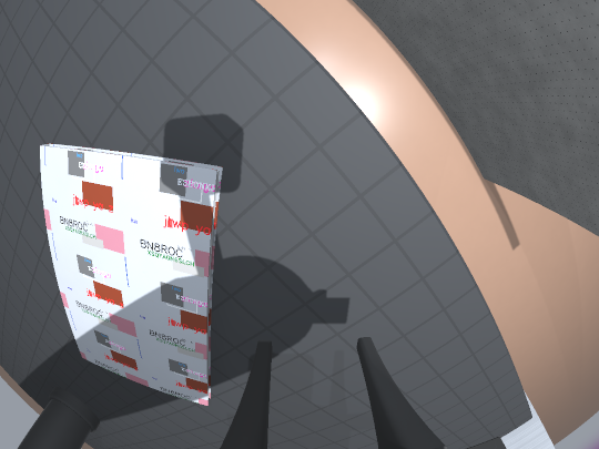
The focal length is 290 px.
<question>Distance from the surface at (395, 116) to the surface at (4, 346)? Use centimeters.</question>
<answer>104.5</answer>
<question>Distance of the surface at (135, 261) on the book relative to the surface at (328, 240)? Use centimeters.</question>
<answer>12</answer>
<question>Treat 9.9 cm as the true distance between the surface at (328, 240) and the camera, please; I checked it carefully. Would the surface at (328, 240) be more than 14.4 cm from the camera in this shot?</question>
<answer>No</answer>
